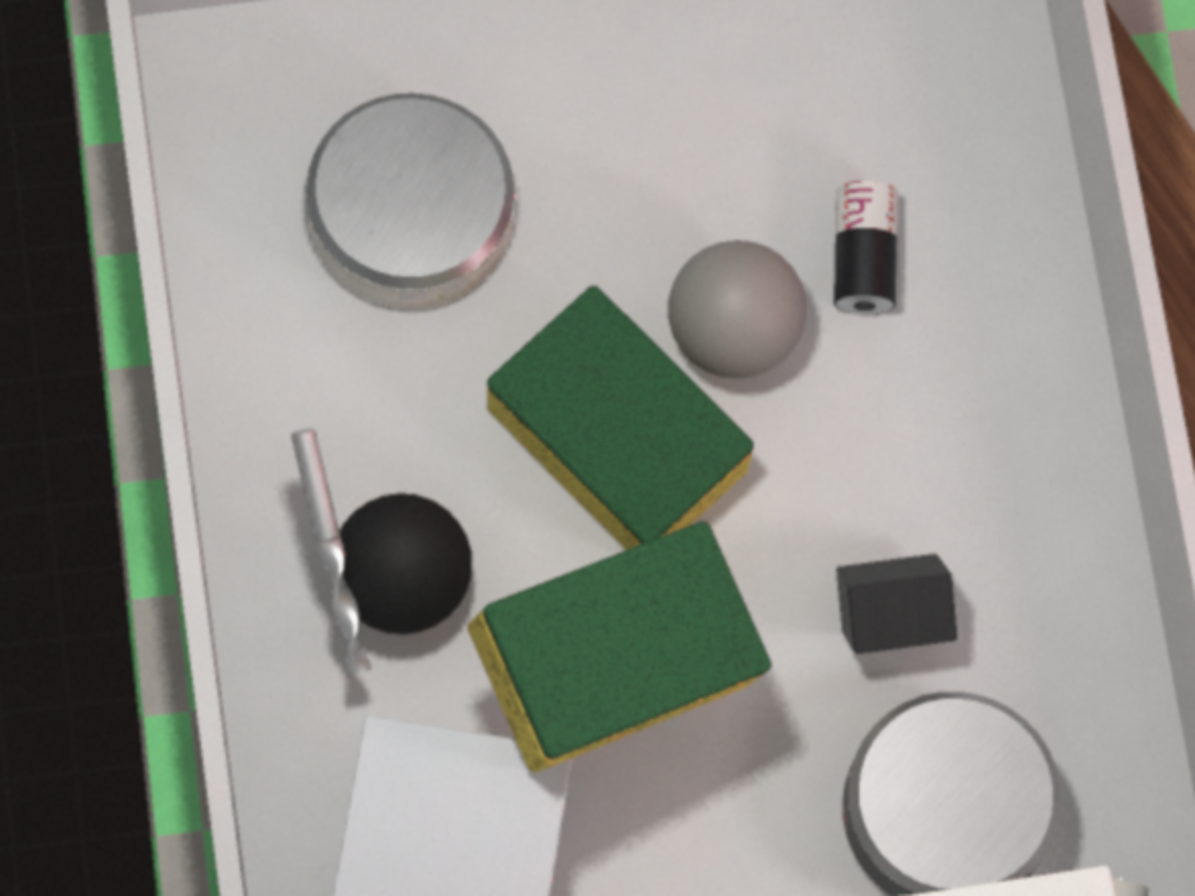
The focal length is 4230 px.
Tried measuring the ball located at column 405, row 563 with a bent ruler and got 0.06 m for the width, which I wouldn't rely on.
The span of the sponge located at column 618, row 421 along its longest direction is 0.1 m.
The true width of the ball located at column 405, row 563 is 0.05 m.
